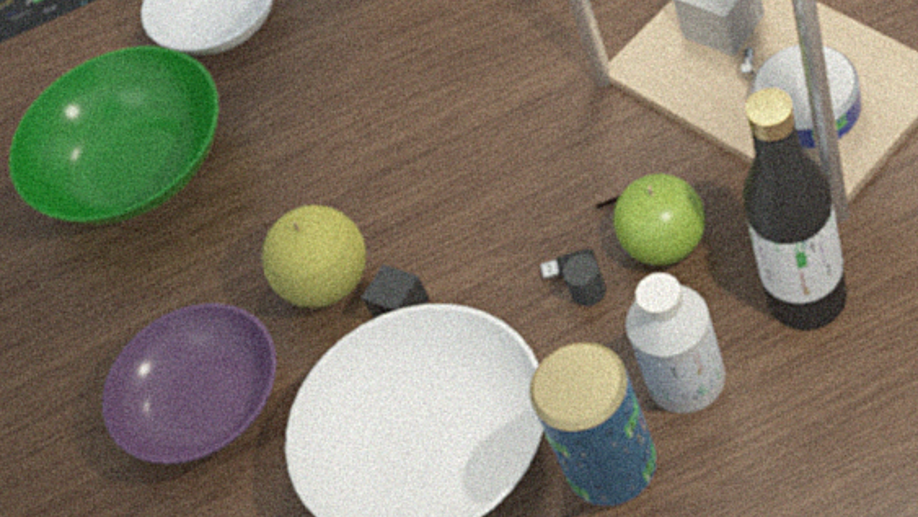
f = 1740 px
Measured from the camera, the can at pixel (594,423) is 113.1 cm away.
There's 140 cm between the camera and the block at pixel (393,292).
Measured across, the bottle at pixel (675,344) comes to 5.8 cm.
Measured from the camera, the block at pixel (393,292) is 140 cm away.
